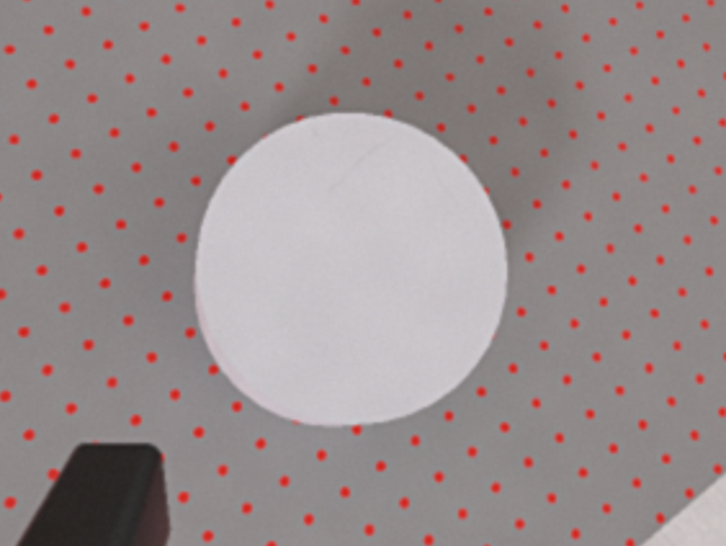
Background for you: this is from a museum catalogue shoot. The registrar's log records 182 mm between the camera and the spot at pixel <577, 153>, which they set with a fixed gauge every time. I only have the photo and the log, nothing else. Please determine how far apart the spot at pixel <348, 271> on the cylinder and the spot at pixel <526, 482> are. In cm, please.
5.1 cm.

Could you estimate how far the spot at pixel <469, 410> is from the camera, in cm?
17.1 cm.

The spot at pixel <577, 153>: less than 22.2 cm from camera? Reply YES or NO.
YES.

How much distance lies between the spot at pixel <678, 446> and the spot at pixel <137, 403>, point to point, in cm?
9.3 cm.

